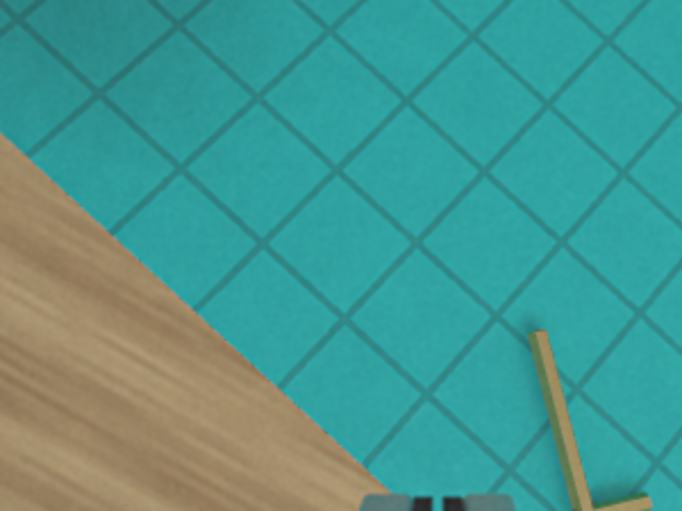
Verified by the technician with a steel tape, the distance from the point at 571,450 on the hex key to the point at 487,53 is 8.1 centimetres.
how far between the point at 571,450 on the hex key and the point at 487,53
The stated value is 8.1 centimetres.
